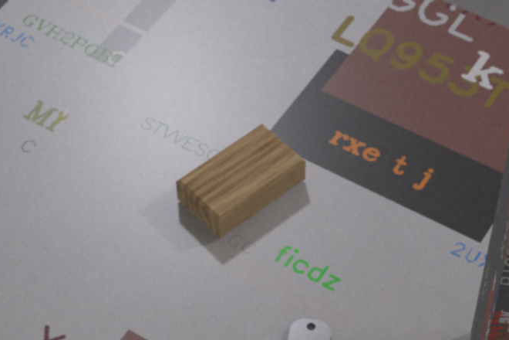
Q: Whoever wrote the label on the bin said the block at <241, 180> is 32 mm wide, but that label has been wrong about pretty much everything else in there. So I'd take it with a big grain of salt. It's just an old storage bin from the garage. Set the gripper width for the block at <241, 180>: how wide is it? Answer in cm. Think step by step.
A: Distance from the camera ≈ 66.2 cm
Edges: (221, 151), (261, 209)
Apparent span = sqrt((261 - 221)^2 + (209 - 151)^2) = 70 px
Focal length ≈ 1410 px
Real span = distance from the camera * apparent span / focal length = 66.2 * 70 / 1410 = 3.3 cm
